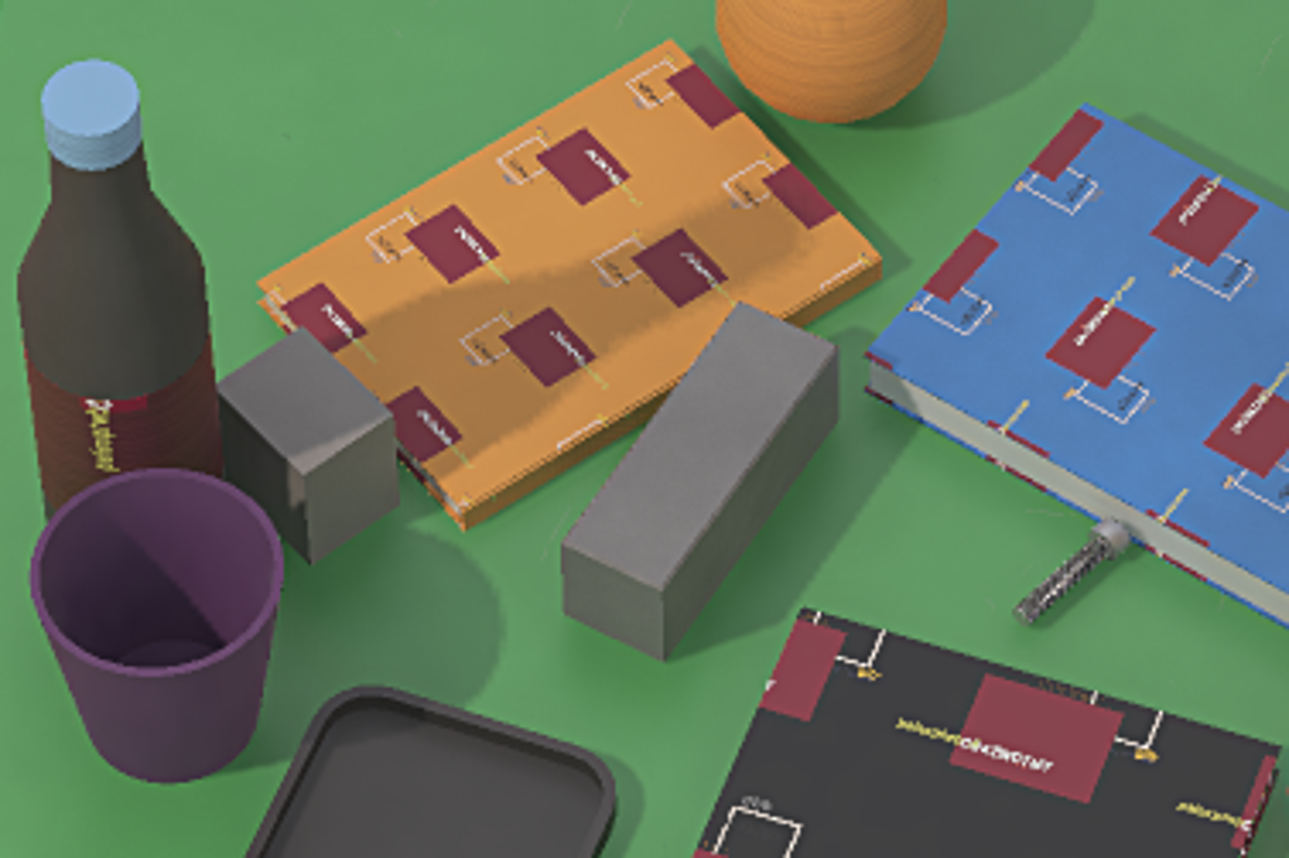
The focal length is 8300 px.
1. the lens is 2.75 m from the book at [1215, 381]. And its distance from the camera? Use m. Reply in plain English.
The distance from the camera to the book at [1215, 381] is 2.75 m.
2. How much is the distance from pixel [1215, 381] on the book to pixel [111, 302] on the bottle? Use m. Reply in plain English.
The direct distance between pixel [1215, 381] on the book and pixel [111, 302] on the bottle works out to 0.39 m.
